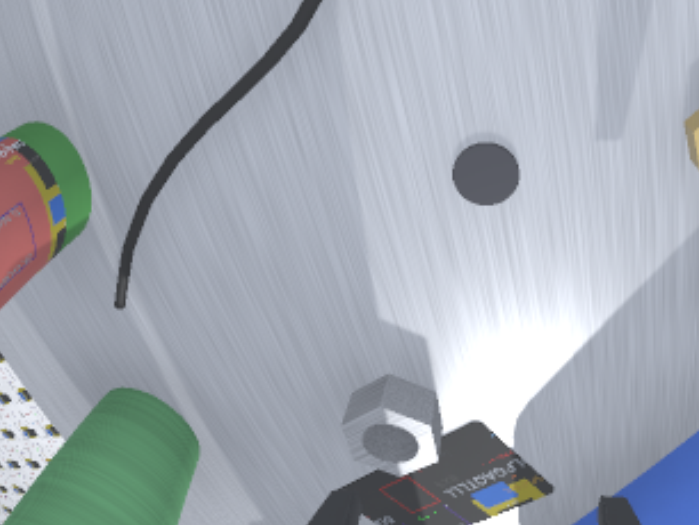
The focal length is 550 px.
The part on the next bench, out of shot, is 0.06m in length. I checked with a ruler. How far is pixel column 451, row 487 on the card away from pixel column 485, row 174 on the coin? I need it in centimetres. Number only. 13.8
